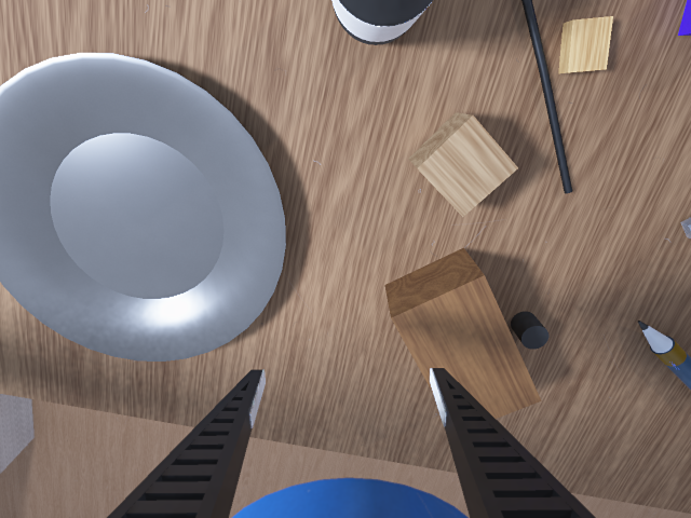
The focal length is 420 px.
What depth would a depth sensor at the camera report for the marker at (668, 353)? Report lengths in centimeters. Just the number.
27.5
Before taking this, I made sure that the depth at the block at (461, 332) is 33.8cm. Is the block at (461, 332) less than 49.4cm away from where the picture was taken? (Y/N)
Y
